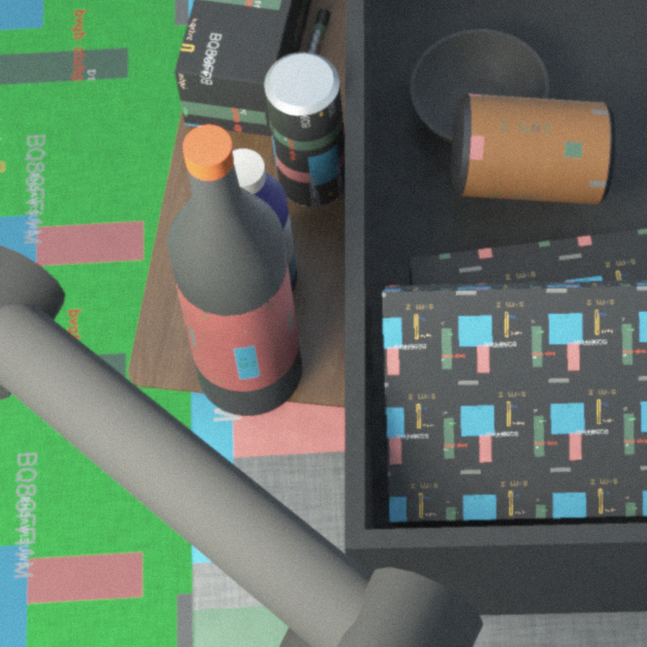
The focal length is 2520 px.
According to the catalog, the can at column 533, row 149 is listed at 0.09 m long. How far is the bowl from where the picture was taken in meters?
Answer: 1.46 m
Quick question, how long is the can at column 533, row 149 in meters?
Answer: 0.09 m
